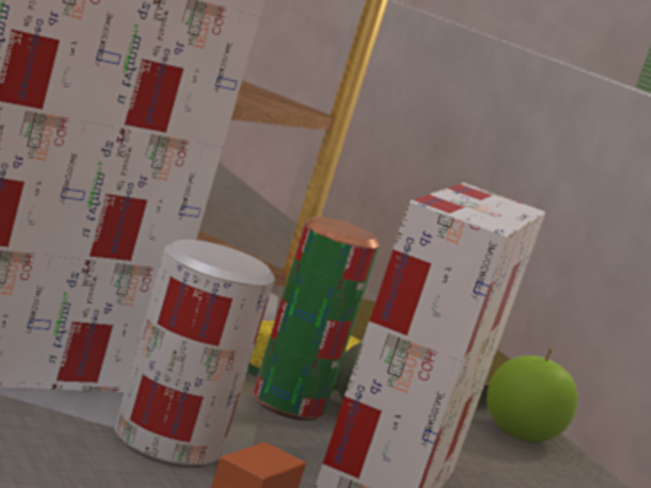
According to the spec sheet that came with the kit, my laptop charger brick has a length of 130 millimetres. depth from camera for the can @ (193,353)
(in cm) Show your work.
True span ≈ 13.1 cm
Endpoints: (159, 462), (224, 247)
Span in the image = √((224 − 159)² + (462 − 247)²) = 225 px
Focal length ≈ 1360 px
Distance = focal length × true span / span in the image = 1360 × 13.1 / 225 = 79.2 cm
